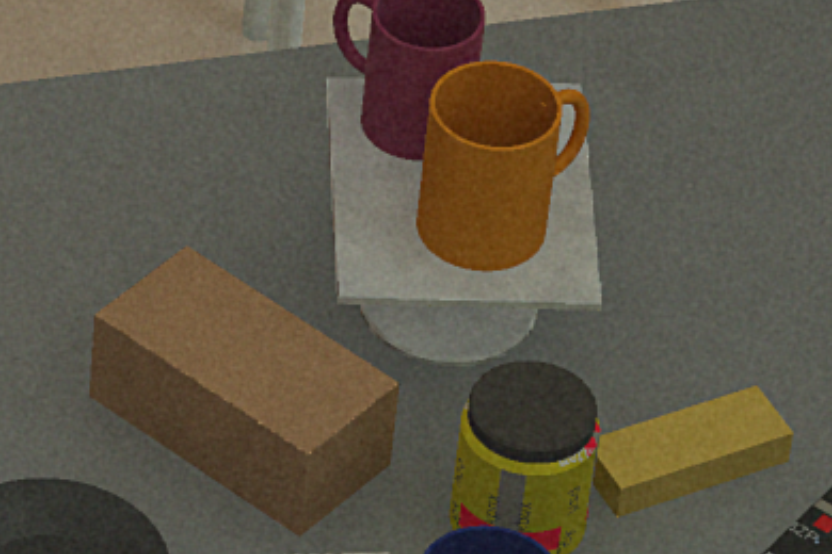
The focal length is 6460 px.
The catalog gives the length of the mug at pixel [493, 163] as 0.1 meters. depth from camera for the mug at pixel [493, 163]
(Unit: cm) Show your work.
Physical size ≈ 10.0 cm (from the question)
Edges: (448, 263), (527, 69)
Size in pixels = √((527 - 448)² + (263 - 69)²) = 209 px
Depth = focal length · physical size / size in pixels = 6460 · 10.0 / 209 = 309.1 cm
